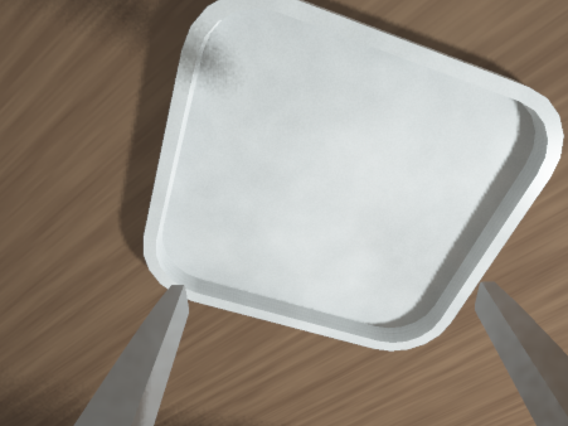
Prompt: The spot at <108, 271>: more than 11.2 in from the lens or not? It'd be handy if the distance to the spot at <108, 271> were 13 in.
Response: No.

